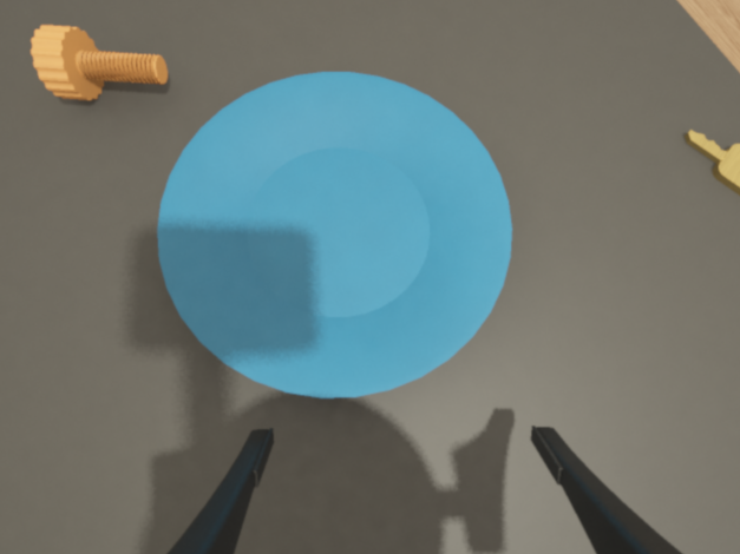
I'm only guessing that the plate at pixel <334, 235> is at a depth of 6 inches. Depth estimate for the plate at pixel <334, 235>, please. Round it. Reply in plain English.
It's about 7 inches away.

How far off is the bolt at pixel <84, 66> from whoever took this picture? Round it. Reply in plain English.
Somewhere near 7 inches.

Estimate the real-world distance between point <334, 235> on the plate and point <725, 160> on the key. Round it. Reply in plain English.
My estimate is 7 inches.

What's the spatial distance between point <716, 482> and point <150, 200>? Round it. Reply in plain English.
Estimated: 10 inches.

